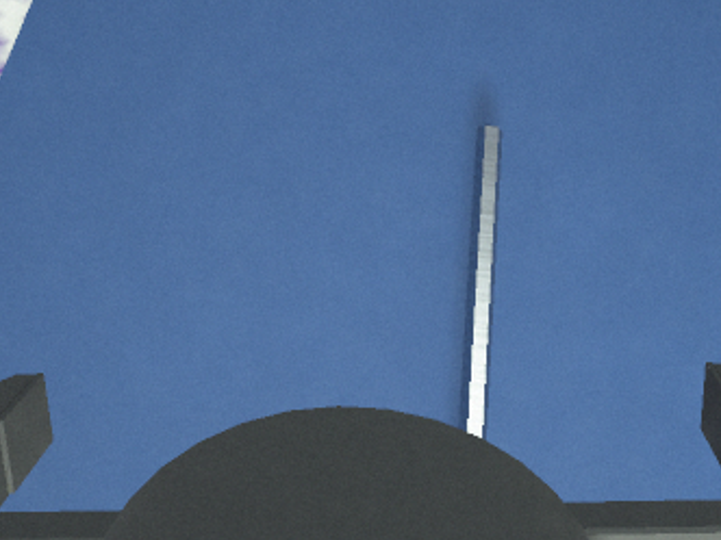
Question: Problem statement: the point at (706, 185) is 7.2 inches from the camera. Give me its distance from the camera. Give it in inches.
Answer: 7.2 inches

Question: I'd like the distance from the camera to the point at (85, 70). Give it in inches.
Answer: 7 inches

